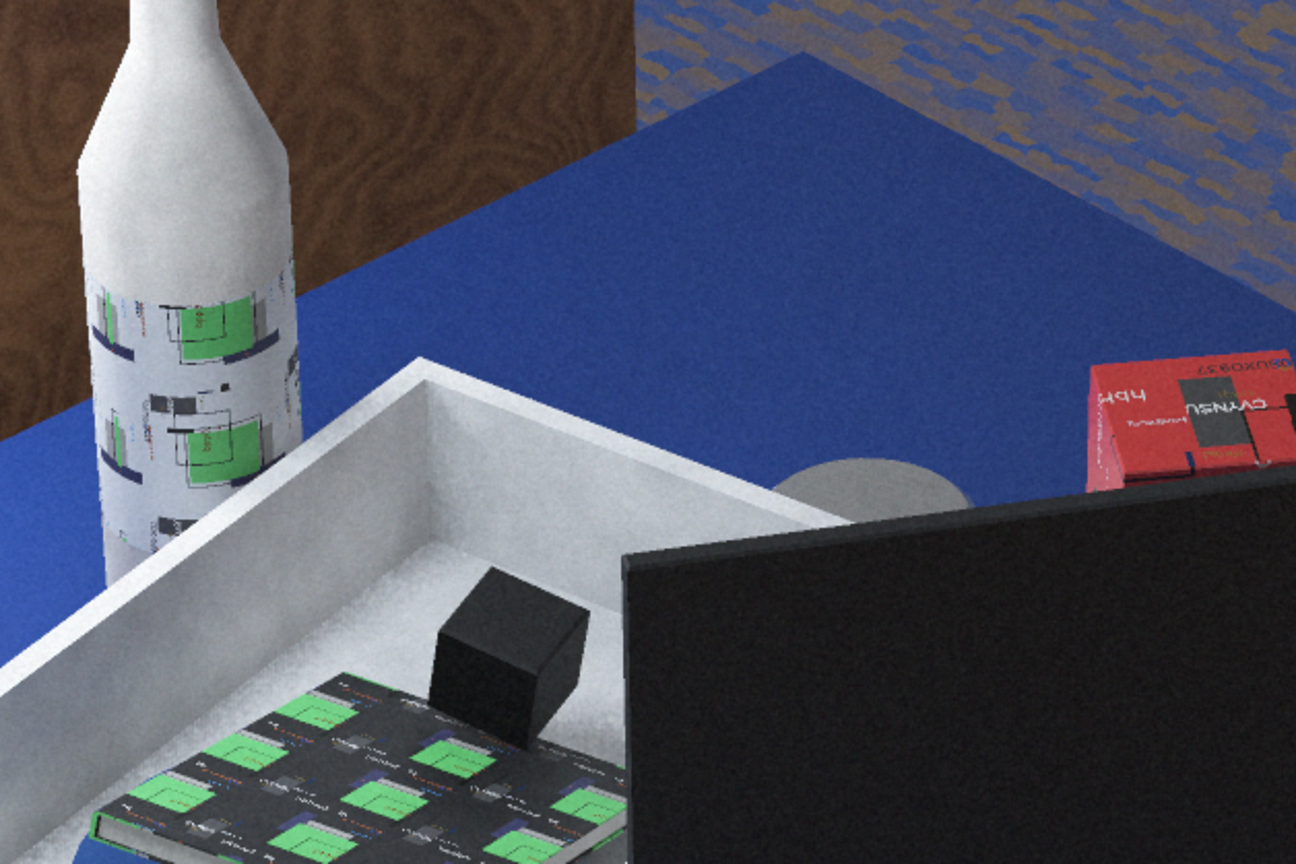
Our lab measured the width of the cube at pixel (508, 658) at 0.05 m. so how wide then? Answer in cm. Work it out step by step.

Physical span = 5.0 cm (your figure)
There's nothing to calculate: the width is 5.0 cm.
